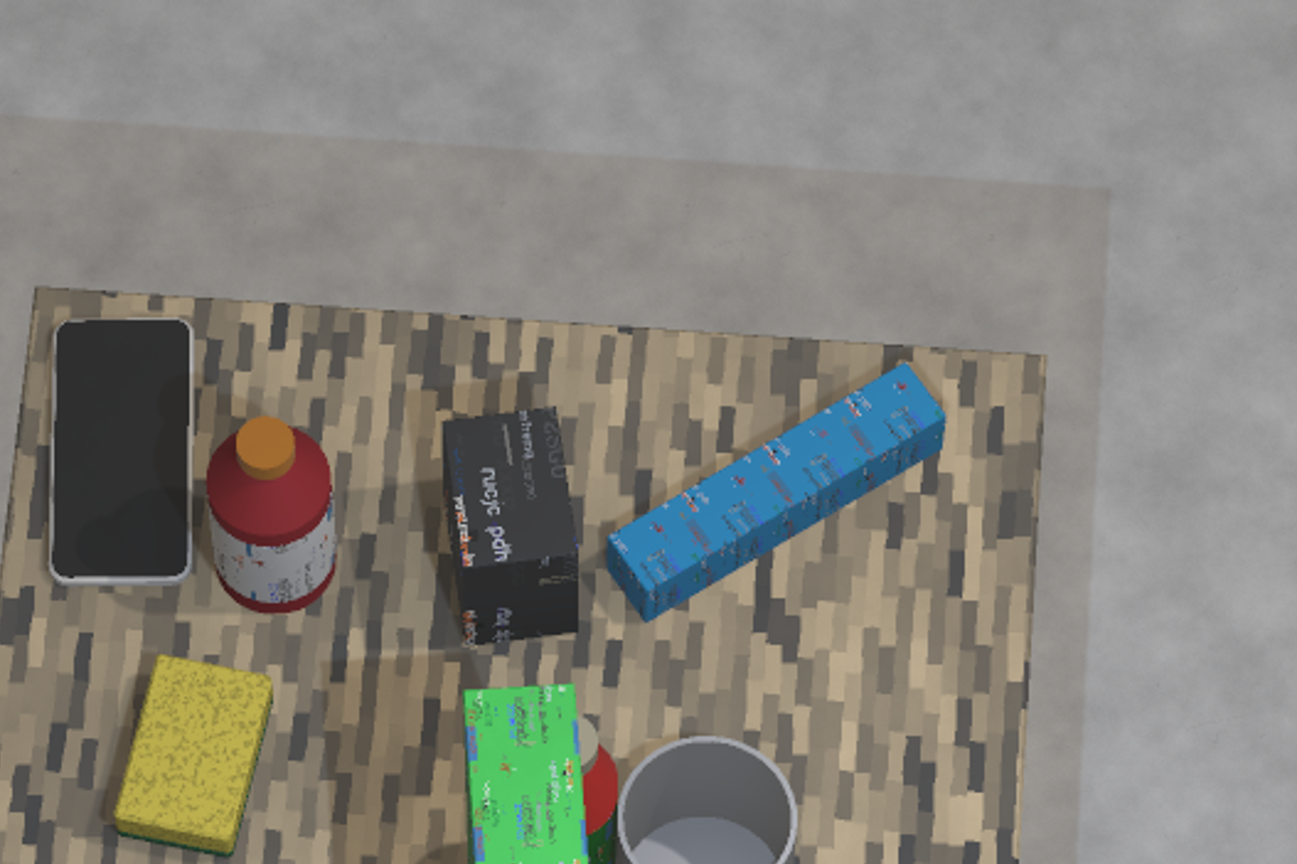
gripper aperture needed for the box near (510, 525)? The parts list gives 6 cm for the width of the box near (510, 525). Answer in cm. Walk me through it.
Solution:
Actual span = 6.0 cm, as given
No estimate is needed, so the answer is 6.0 cm.
